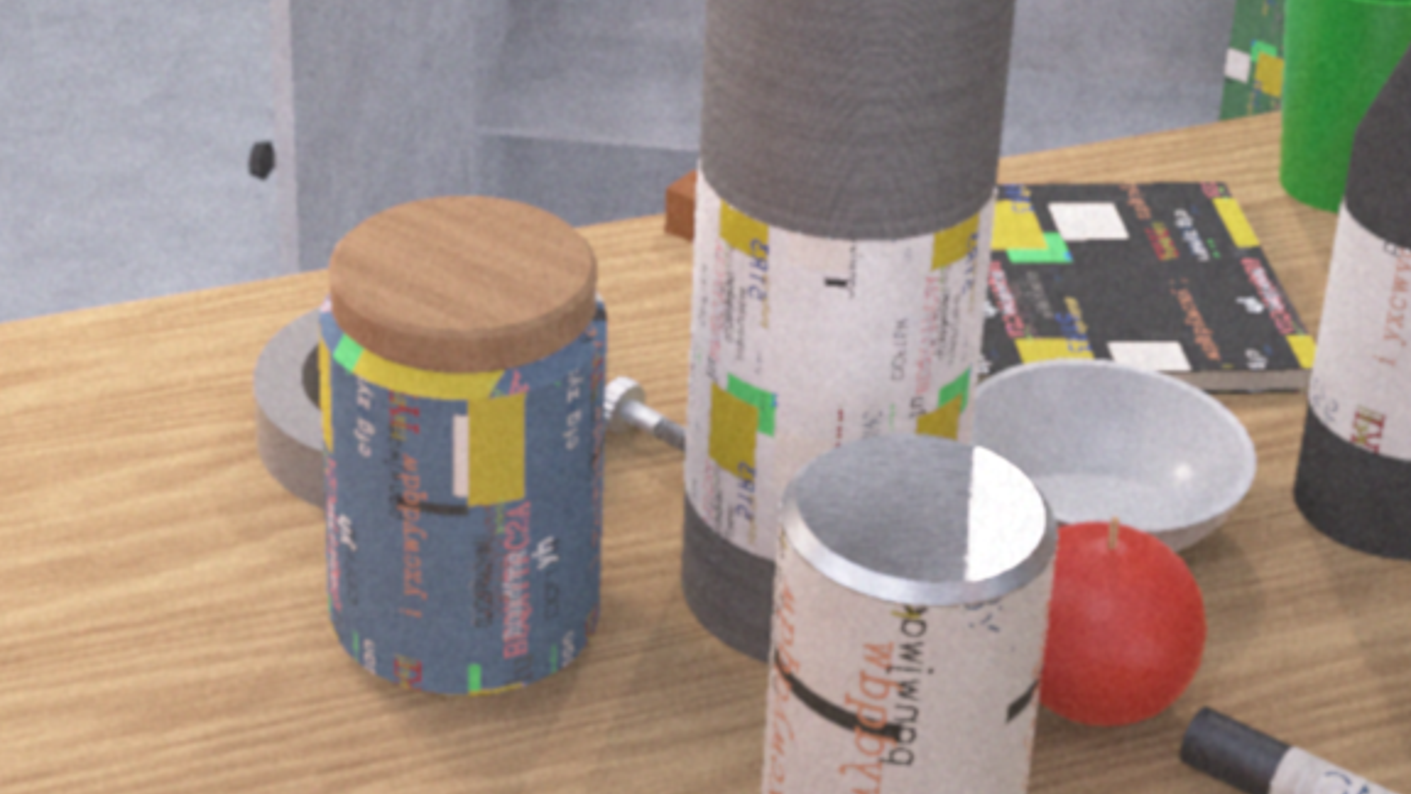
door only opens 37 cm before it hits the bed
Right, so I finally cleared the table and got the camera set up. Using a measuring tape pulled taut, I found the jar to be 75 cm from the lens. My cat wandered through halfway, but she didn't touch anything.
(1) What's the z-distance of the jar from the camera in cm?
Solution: 75
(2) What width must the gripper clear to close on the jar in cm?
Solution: 8
